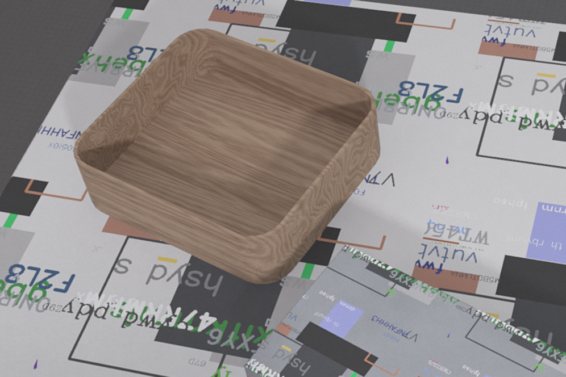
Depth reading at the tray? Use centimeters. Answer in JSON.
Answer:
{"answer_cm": 67.9}
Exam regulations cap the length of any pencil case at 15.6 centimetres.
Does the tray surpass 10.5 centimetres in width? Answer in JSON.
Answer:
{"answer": true}
